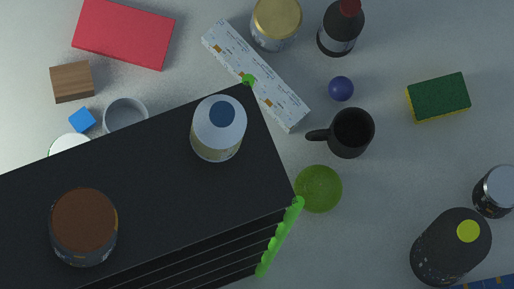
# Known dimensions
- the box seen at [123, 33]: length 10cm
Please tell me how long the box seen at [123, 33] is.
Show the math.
True size ≈ 10.0 cm (as stated)
No estimate is needed, so the answer is 10.0 cm.
